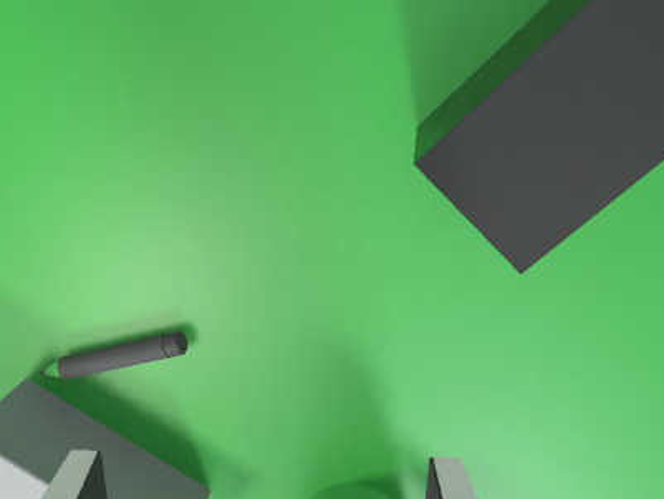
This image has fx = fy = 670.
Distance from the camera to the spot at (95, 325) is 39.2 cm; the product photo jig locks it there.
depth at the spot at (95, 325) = 39.2 cm
